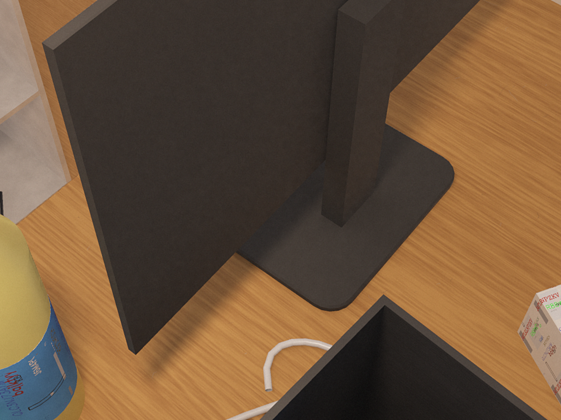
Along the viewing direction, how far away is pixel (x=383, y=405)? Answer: About 0.722 meters
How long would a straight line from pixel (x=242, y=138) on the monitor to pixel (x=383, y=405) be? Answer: About 0.237 meters
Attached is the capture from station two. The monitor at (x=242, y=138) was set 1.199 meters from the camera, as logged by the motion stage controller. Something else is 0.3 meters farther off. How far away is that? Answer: 1.499 meters
